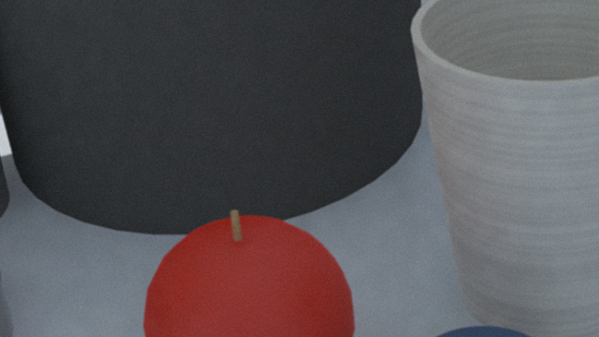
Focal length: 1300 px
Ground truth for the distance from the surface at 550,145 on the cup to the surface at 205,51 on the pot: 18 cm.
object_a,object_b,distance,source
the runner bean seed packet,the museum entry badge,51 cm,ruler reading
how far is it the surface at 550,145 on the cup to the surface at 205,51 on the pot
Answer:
18 cm
